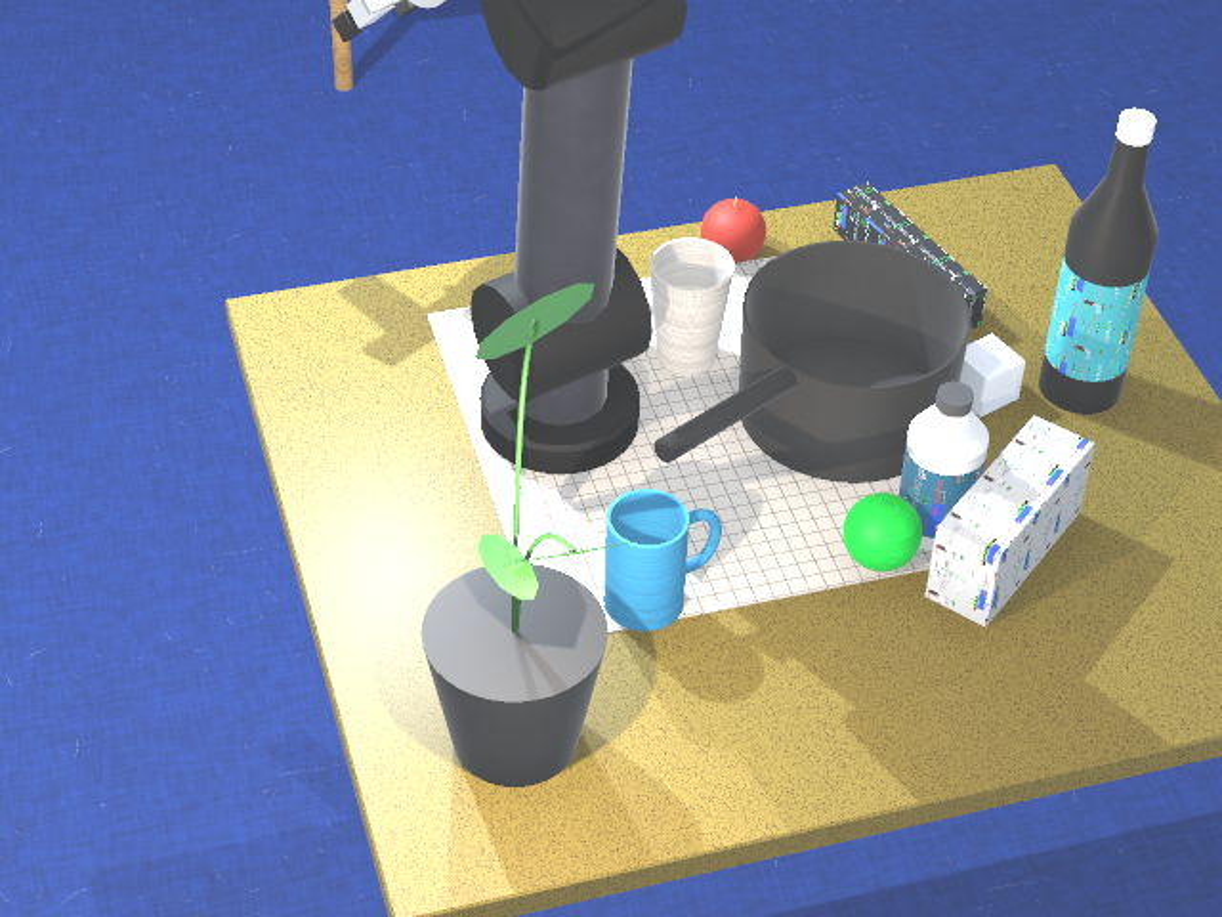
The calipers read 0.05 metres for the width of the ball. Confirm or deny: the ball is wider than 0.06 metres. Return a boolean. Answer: false
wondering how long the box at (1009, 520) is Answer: approximately 0.14 metres
